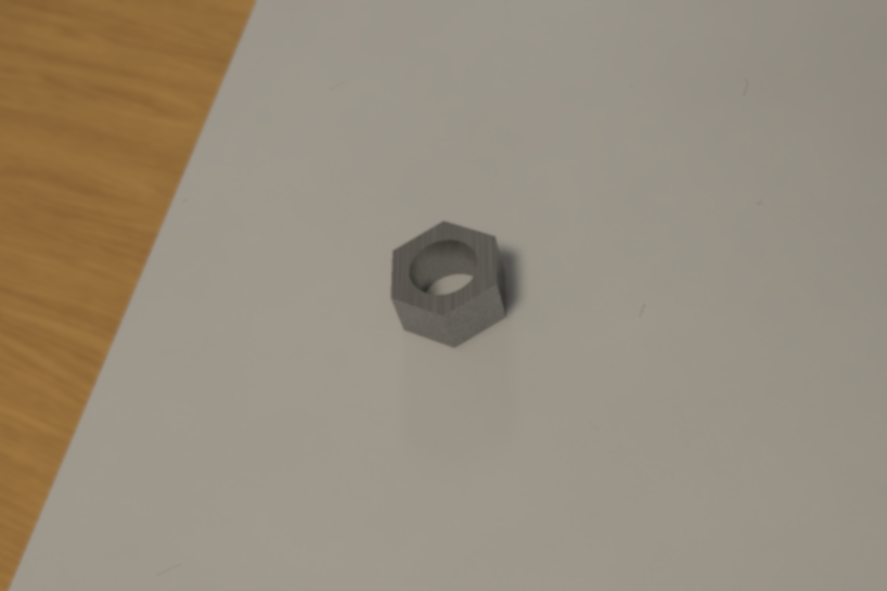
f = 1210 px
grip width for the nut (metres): 0.02
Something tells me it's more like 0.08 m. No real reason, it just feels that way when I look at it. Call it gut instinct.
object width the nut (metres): 0.02
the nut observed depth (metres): 0.23
